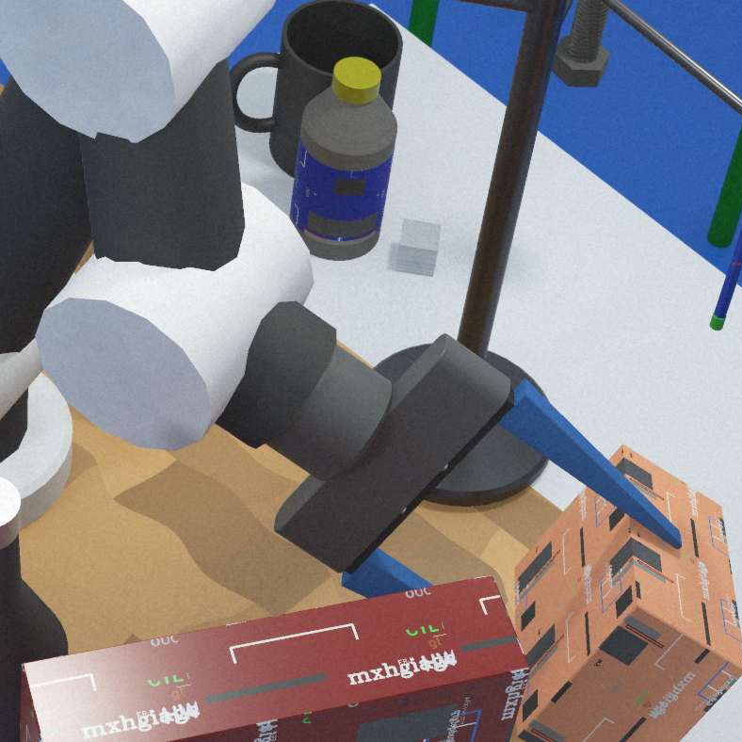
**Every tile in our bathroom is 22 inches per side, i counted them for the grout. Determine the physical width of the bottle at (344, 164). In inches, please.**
Somewhere near 2.4 inches.

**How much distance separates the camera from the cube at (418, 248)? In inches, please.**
Roughly 62.3 inches from the viewpoint.

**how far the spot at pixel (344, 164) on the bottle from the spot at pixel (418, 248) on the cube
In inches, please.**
My estimate is 3.4 inches.

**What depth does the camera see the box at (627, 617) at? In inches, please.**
About 46.7 inches from the camera.

